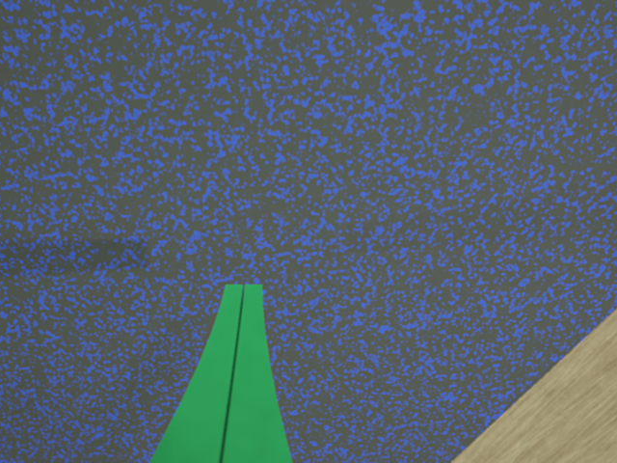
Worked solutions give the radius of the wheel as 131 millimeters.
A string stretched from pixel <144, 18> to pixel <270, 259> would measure 120 millimeters.
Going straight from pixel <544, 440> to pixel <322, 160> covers 1925 millimeters.
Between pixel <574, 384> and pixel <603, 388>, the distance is 116 millimeters.
